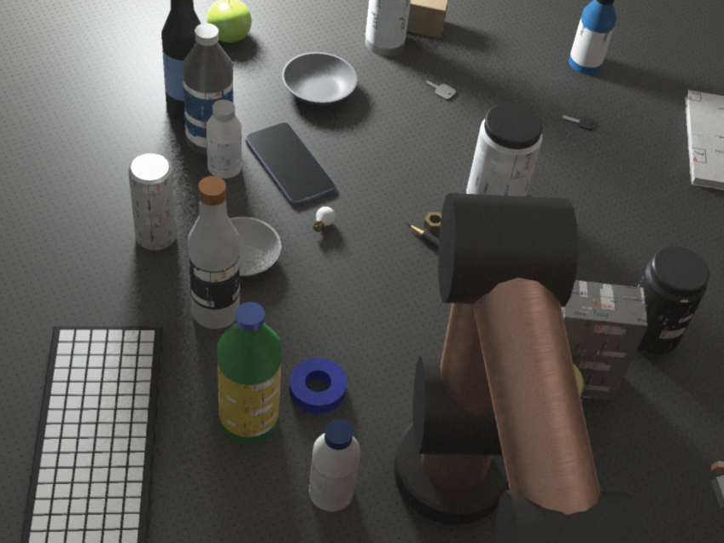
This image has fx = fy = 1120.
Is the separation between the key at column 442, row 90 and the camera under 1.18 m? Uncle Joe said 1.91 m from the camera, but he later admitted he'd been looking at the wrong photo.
Nope
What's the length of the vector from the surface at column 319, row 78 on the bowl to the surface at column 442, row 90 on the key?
Roughly 0.19 m
